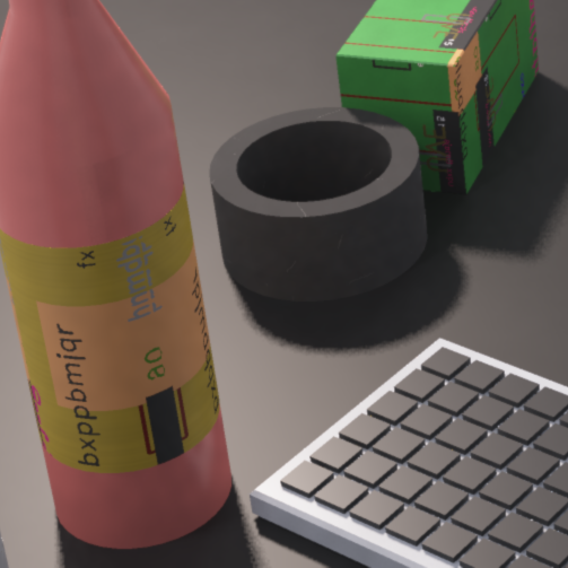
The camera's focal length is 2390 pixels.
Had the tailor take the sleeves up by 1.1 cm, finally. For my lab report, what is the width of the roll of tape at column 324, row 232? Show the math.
Distance from the camera ≈ 114.4 cm
Endpoints: (217, 220), (421, 188)
Size in the image = √((421 - 217)² + (220 - 188)²) = 206 px
Physical size = distance from the camera × size in the image / focal length = 114.4 × 206 / 2390 = 9.9 cm
